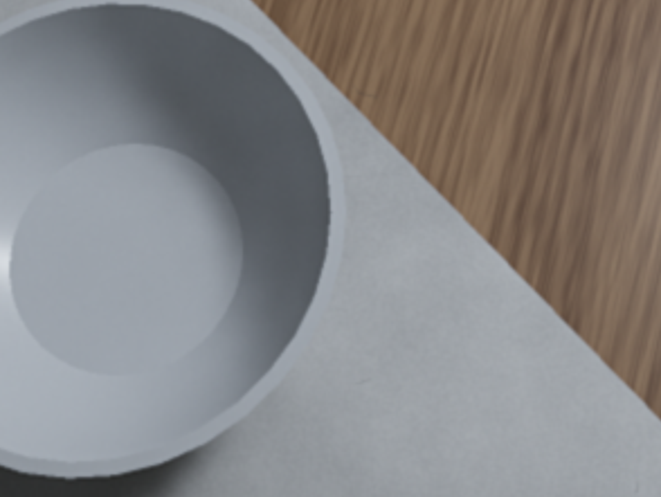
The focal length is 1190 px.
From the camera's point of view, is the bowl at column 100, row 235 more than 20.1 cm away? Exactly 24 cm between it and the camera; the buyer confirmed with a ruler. yep
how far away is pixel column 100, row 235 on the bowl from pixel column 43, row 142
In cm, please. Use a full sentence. A straight line from pixel column 100, row 235 on the bowl to pixel column 43, row 142 would be 2.3 cm long.
